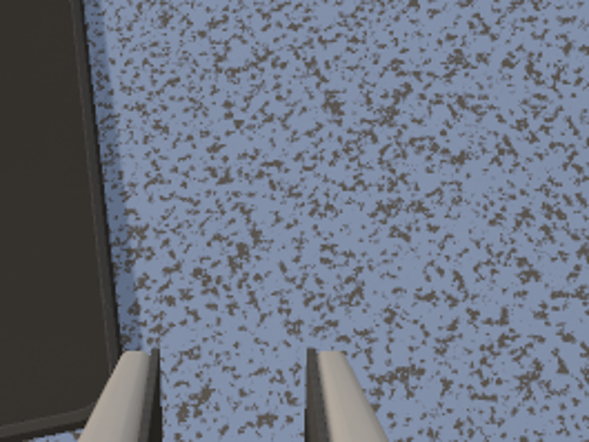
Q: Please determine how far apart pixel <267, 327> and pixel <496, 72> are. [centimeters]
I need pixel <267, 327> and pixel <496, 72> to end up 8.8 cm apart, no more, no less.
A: 8.4 cm.
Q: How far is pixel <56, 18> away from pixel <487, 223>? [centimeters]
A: 12.3 cm.
